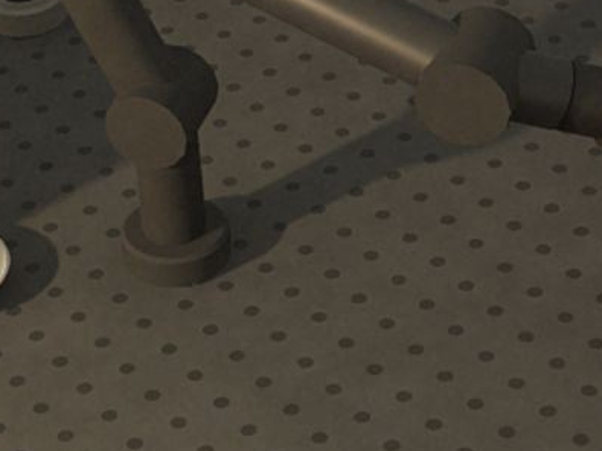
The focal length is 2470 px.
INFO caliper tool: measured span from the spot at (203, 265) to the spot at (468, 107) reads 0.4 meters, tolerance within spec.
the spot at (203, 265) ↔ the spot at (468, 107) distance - 0.4 meters.
